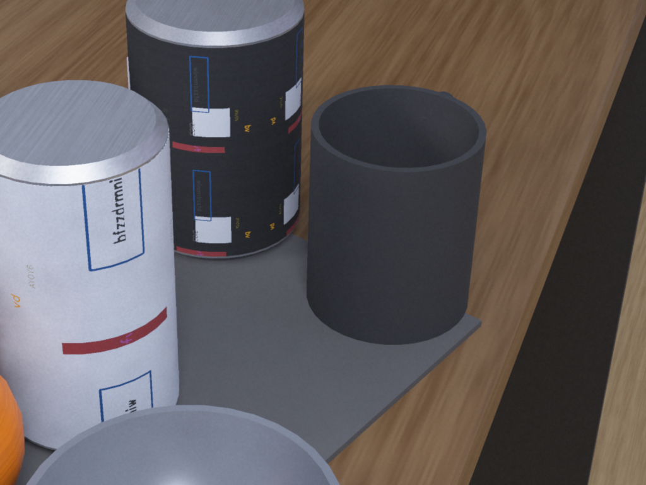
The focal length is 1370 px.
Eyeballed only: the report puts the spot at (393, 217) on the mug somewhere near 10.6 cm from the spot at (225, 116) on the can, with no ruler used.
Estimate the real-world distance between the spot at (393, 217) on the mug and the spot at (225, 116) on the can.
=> about 8.6 cm
